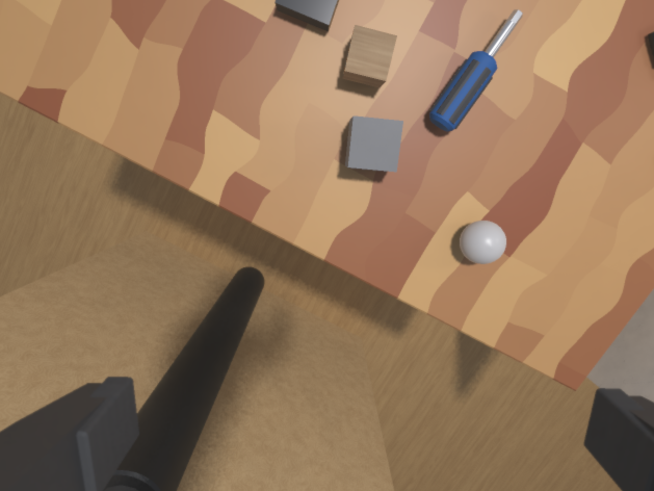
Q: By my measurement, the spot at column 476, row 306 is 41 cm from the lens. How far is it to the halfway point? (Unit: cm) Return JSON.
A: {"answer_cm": 20.5}
